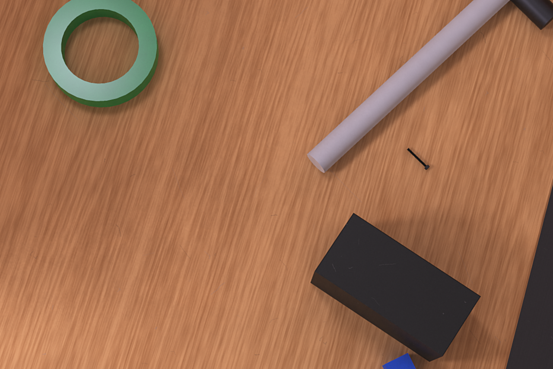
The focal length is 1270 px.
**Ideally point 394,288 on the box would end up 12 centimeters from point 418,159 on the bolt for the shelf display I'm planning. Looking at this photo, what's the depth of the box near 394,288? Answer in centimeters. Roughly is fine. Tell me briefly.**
About 113 centimeters from the camera.

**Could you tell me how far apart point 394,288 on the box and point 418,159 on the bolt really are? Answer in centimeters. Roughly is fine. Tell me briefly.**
About 17 centimeters.

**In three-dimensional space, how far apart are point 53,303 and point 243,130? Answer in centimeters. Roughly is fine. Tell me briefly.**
25 centimeters

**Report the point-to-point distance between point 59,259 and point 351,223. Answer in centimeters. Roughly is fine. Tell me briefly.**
Estimated: 29 centimeters.

